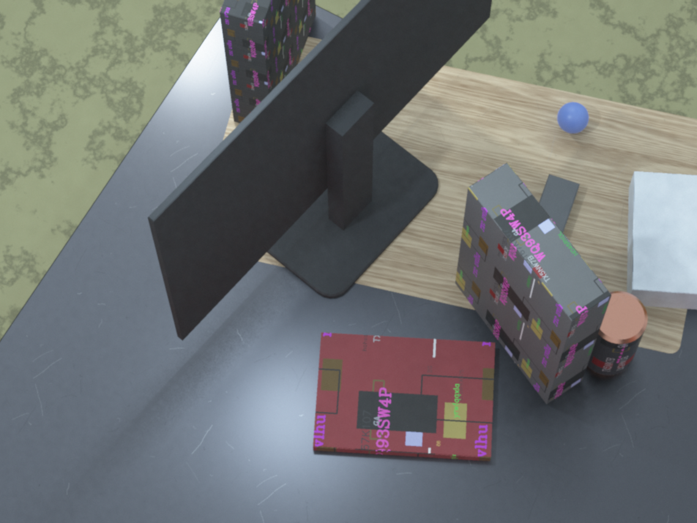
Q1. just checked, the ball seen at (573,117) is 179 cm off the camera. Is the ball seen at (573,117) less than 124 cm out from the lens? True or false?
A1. false

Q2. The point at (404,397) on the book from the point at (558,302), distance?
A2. It comes to 24 cm.

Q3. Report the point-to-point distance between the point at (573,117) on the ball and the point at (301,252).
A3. It comes to 29 cm.

